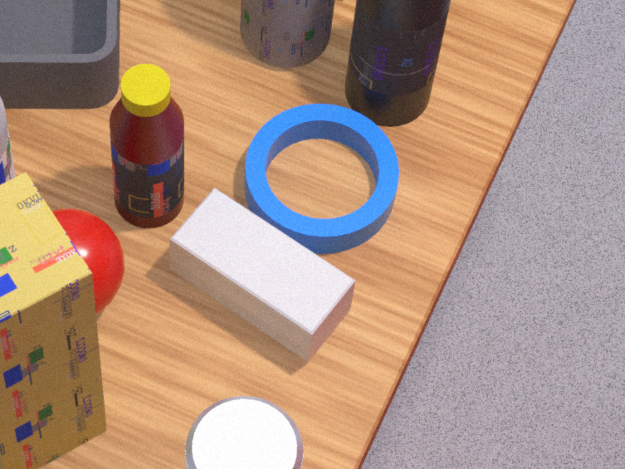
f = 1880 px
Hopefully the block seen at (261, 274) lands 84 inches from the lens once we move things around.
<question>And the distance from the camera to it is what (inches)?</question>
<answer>46.7 inches</answer>
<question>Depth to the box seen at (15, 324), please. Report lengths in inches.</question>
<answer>38.7 inches</answer>
